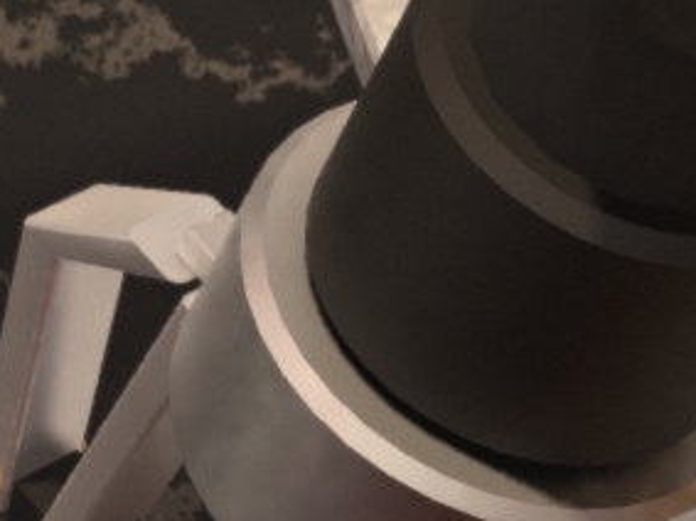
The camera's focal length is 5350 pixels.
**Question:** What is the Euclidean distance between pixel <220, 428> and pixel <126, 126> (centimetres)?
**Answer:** 126.3

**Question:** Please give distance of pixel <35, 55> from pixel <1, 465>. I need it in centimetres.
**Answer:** 118.9

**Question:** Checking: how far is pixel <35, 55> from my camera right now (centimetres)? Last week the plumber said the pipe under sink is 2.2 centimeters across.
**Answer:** 202.6

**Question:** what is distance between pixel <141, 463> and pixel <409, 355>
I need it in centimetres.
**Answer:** 10.5

